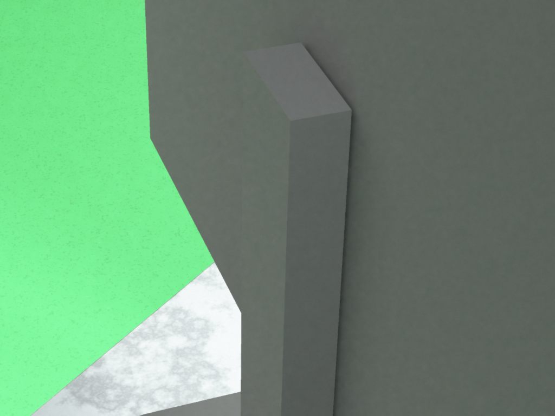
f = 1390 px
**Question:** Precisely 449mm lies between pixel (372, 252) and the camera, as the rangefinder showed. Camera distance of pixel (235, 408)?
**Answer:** 648mm

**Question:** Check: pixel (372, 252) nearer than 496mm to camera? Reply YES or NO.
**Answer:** YES

